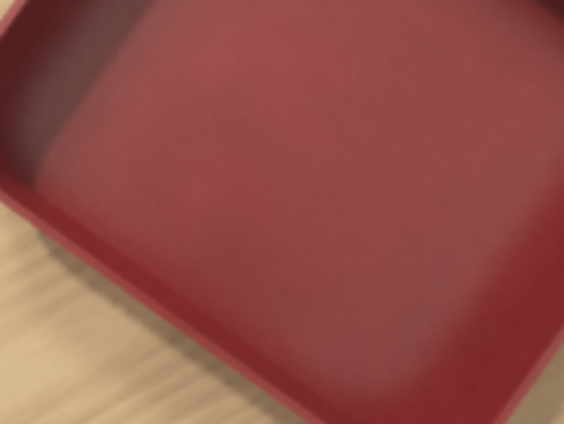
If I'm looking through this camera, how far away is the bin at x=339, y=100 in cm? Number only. 39.6
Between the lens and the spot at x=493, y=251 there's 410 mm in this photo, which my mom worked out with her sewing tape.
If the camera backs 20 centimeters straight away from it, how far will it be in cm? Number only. 61
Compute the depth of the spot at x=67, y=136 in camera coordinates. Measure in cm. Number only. 39.1
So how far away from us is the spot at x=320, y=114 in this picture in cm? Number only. 40
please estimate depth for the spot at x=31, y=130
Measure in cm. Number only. 38.9
